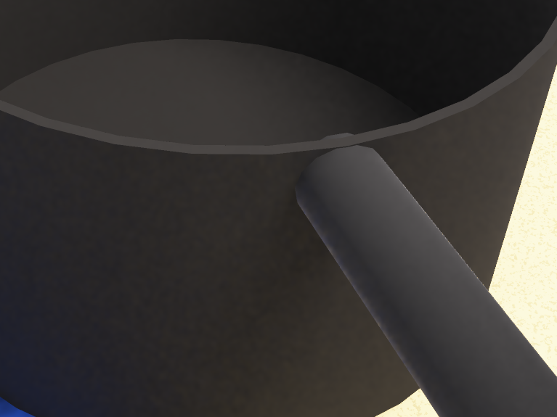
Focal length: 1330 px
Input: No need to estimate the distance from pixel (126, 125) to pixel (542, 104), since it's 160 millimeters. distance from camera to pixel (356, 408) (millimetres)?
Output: 365 millimeters
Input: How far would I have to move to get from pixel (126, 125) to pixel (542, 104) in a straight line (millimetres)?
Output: 160 millimeters
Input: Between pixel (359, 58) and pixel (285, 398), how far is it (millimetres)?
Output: 167 millimeters
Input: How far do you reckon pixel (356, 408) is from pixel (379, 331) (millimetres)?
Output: 32 millimeters
